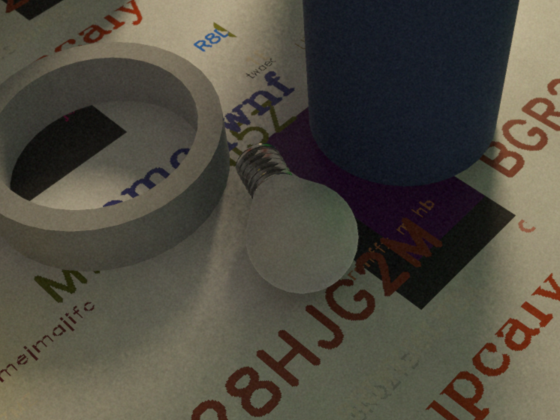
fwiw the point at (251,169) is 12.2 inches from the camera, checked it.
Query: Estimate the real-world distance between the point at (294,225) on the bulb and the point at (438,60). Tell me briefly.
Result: 2.8 inches
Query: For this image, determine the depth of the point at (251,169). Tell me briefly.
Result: 12.2 inches, as you mentioned.
